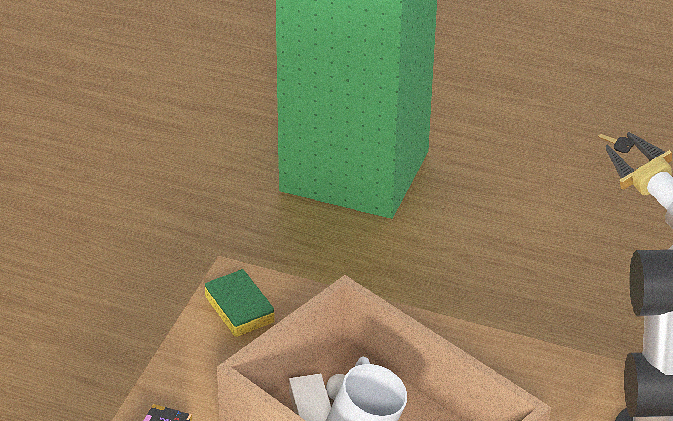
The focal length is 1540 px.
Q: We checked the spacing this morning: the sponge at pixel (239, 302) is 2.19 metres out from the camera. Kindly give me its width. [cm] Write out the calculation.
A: Distance = 219.0 cm (given)
Edge pixels: (220, 317), (258, 288)
Size in pixels = √((258 - 220)² + (317 - 288)²) = 48 px
Actual size = distance × size in pixels / focal length = 219.0 × 48 / 1540 = 6.8 cm
